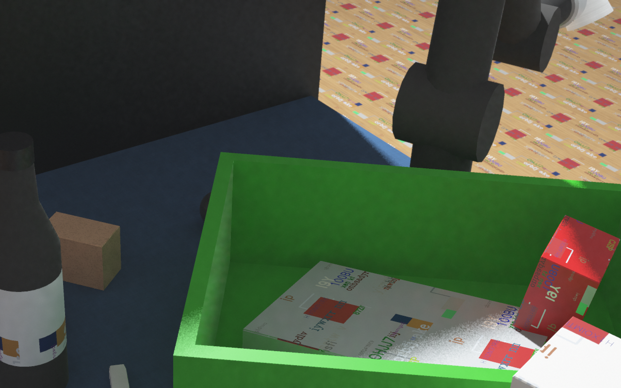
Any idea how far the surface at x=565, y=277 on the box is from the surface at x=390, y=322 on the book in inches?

About 6 inches

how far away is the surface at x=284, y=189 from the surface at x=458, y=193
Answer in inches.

About 7 inches

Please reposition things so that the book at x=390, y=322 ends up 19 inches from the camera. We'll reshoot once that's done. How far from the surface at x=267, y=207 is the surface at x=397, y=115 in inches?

About 6 inches

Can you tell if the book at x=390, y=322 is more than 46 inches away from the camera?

No

